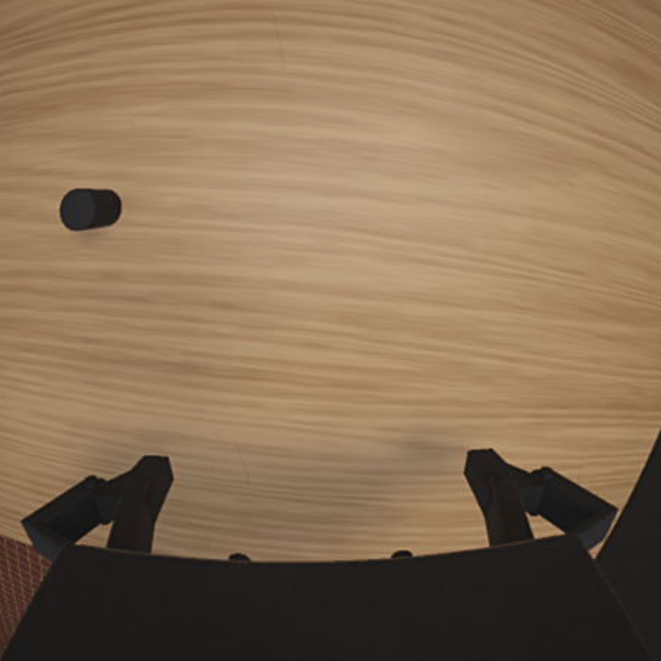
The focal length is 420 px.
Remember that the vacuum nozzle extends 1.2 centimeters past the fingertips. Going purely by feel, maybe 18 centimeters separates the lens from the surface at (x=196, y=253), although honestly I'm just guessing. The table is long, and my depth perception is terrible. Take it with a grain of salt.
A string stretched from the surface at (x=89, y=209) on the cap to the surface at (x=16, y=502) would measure 18.8 centimeters.
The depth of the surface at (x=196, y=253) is 15.4 centimeters.
